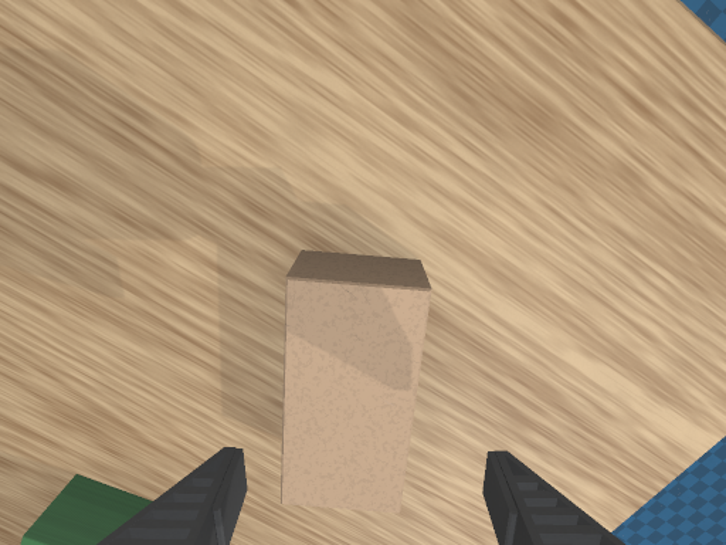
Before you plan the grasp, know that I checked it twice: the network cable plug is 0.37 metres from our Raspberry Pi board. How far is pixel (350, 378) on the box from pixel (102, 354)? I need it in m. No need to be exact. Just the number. 0.12
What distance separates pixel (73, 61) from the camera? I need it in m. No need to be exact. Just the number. 0.15
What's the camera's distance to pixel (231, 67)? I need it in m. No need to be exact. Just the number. 0.15
